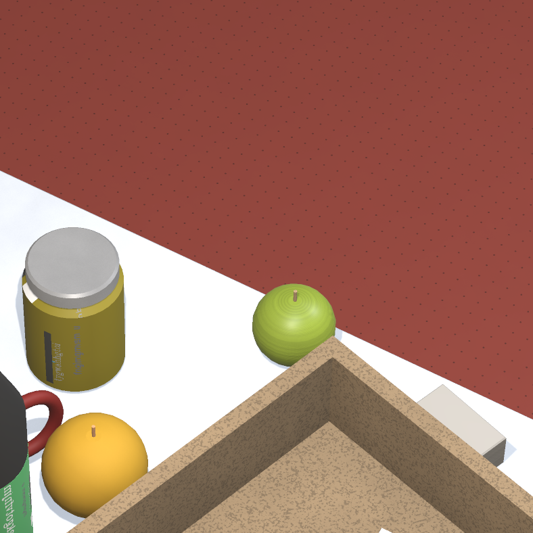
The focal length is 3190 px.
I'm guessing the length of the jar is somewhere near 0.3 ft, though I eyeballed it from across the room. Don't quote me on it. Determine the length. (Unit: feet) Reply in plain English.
Probably 0.4 ft.
